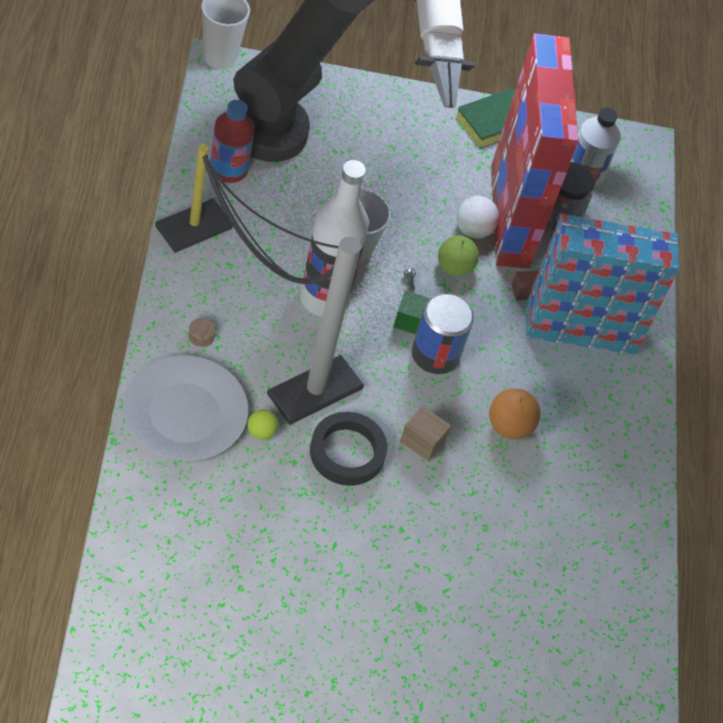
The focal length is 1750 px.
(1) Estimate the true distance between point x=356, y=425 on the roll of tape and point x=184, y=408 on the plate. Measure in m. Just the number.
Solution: 0.24
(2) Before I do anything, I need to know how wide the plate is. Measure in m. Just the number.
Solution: 0.17
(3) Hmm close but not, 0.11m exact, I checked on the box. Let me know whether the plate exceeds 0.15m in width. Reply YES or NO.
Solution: NO
